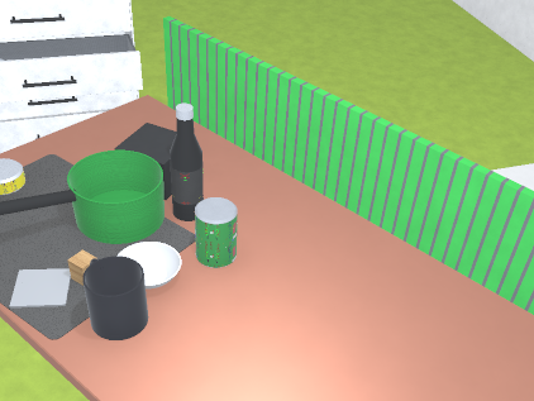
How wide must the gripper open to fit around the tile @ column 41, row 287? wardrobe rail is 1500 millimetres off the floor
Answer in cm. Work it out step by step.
Depth ≈ 109.7 cm
Endpoints: (13, 289), (69, 287)
Apparent size = √((69 - 13)² + (289 - 287)²) = 56 px
Focal length ≈ 650 px
Physical size = depth × apparent size / focal length = 109.7 × 56 / 650 = 9.5 cm
